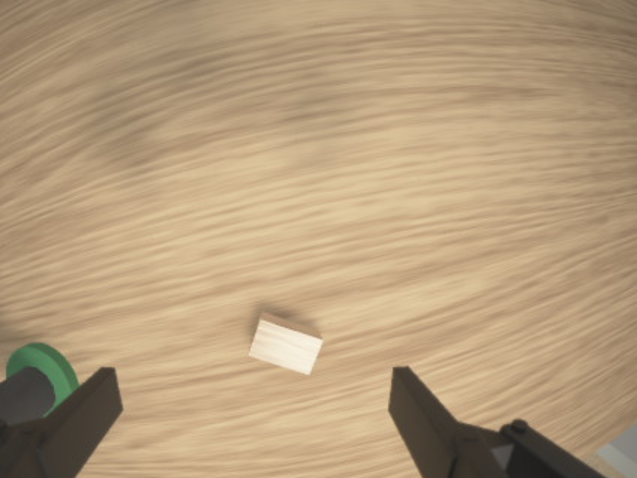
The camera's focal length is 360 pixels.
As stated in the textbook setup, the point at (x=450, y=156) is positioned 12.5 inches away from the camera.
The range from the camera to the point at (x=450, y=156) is 12.5 inches.
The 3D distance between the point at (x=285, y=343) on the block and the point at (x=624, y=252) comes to 17.1 inches.
